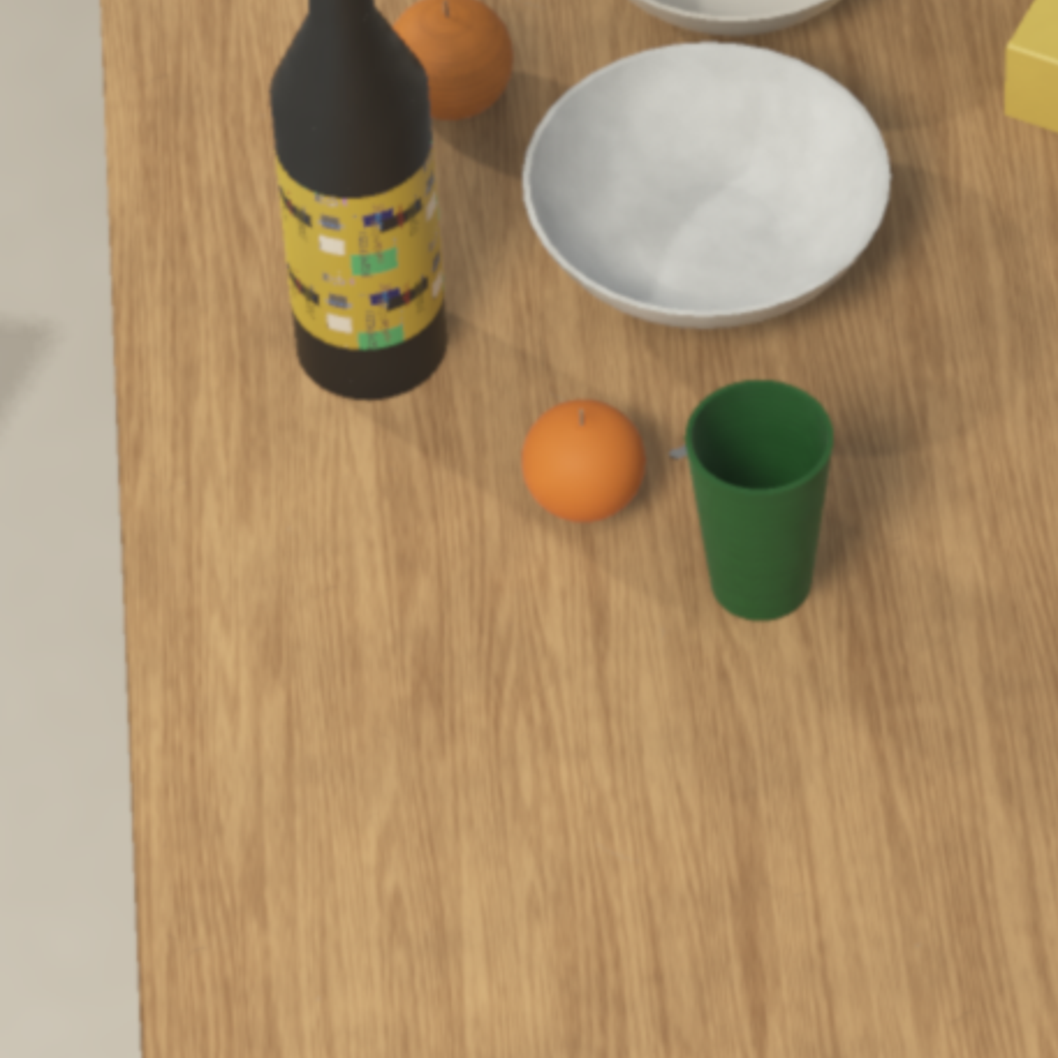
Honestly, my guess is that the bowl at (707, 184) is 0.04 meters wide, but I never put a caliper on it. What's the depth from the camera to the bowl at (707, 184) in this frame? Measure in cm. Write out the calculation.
Real size: about 18.2 cm
Edges: (524, 186), (887, 186)
Apparent size = 887 - 524 = 363 px
Focal length: about 5810 px
Depth = focal length * real size / apparent size = 5810 * 18.2 / 363 = 291.3 cm
